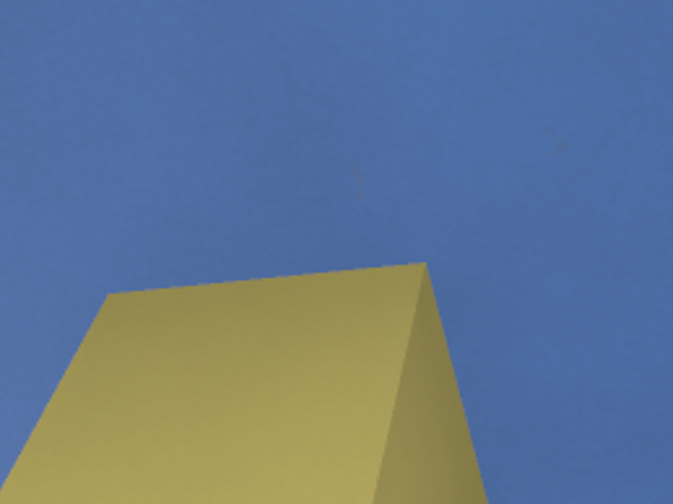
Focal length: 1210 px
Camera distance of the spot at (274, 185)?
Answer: Approximately 110 mm
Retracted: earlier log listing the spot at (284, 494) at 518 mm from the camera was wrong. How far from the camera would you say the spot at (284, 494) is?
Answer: Approximately 91 mm
